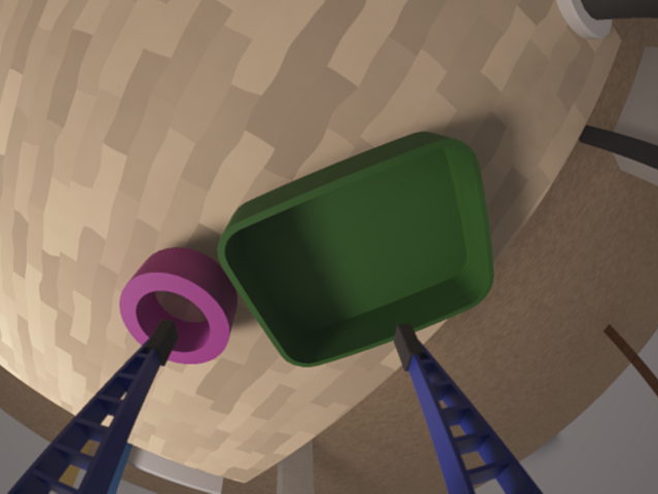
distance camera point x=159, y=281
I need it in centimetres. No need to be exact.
I'd estimate 23 centimeters.
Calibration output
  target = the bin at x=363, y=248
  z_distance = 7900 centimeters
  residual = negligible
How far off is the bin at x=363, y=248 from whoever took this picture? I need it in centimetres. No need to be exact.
About 29 centimeters, going by the photo. Is 7900 centimeters a typo?
